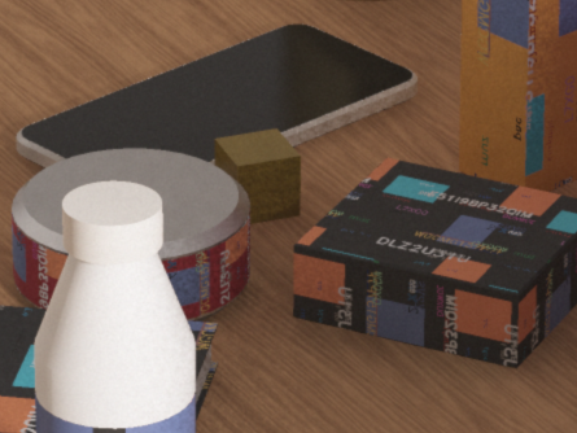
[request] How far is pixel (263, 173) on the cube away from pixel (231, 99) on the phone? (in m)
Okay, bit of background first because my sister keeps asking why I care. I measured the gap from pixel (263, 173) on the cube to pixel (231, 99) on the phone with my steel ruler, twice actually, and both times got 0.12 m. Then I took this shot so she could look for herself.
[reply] 0.12
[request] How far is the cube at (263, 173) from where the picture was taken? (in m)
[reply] 2.4
